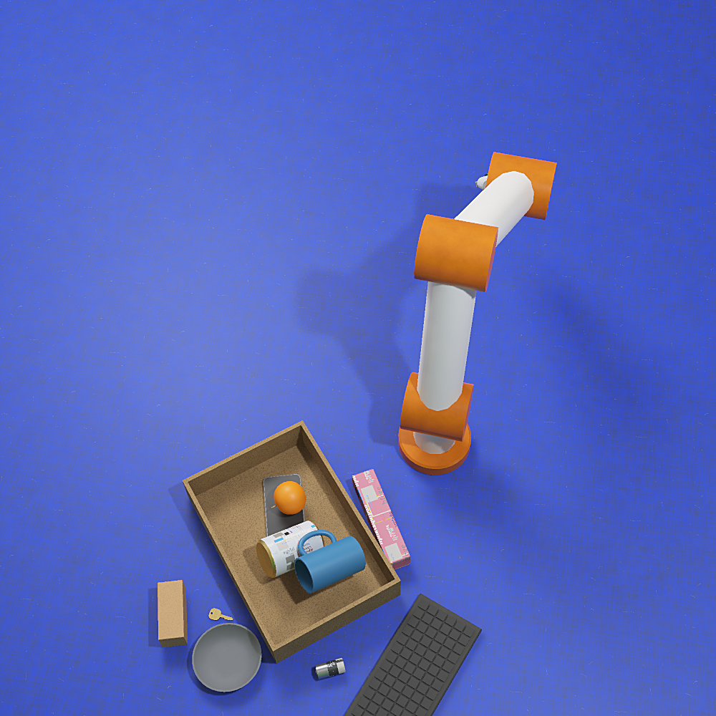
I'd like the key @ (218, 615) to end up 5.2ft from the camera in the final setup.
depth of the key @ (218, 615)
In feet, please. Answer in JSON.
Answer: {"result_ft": 6.8}
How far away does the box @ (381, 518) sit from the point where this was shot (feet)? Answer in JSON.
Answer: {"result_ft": 7}
